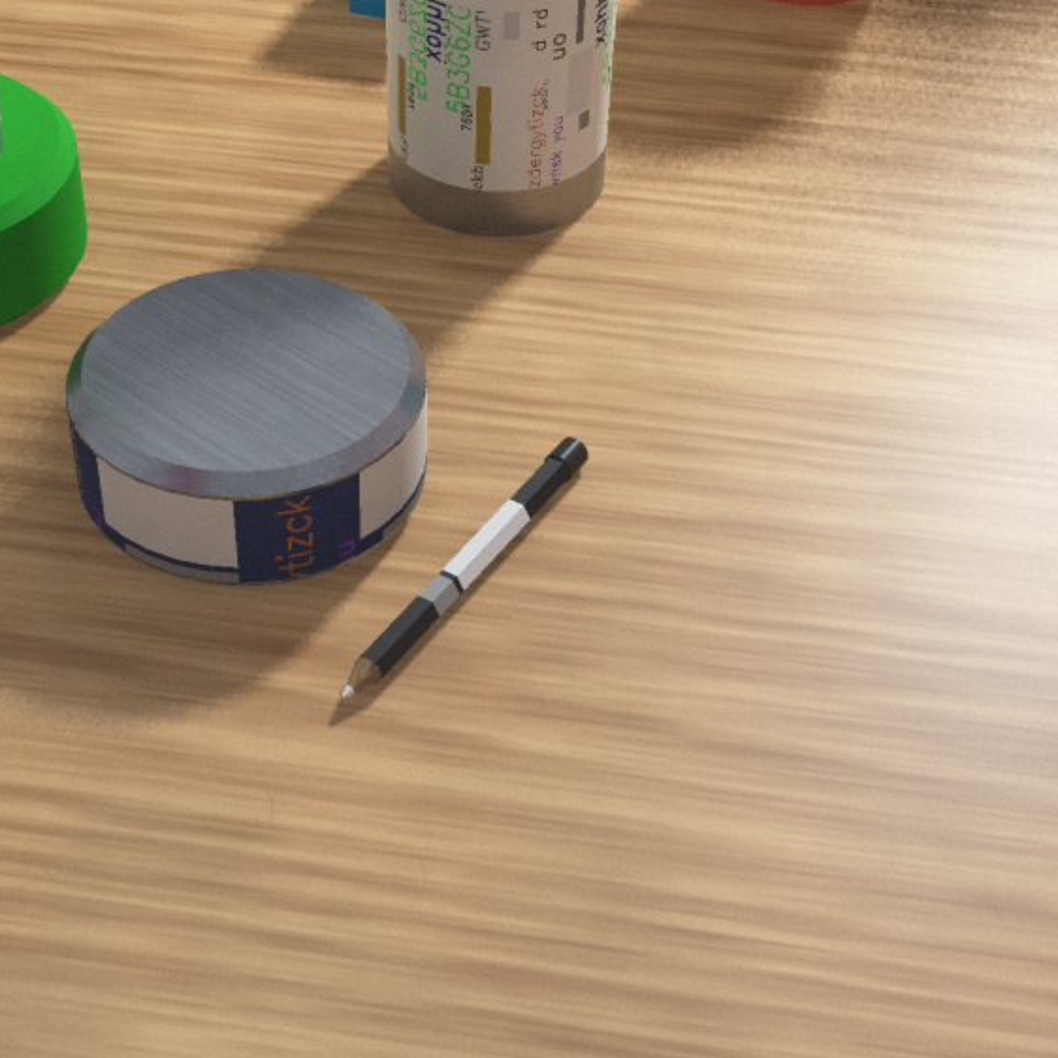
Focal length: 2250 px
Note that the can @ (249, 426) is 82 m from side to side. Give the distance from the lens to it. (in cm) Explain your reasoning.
82 m can't be right, so I'll go by the picture.
Physical size ≈ 8.2 cm
Endpoints: (70, 427), (426, 427)
Apparent size = 426 - 70 = 356 px
Depth = focal length * physical size / apparent size = 2250 * 8.2 / 356 = 51.8 cm
